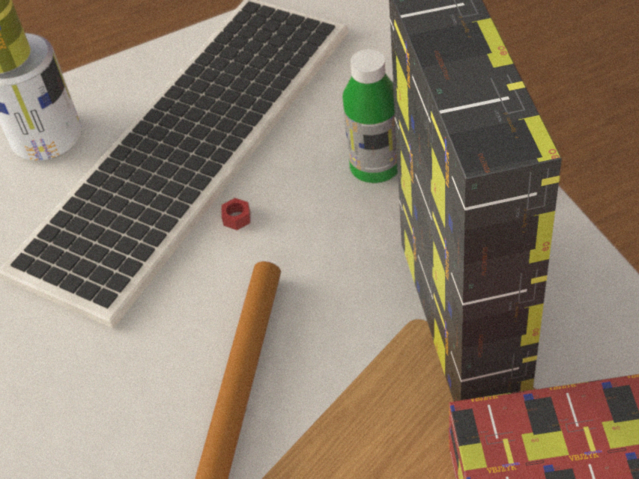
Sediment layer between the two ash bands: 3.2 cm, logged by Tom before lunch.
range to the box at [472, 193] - 60.8 cm.
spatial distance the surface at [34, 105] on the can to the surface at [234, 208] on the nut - 21.6 cm.
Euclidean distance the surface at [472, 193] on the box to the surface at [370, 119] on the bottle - 32.6 cm.
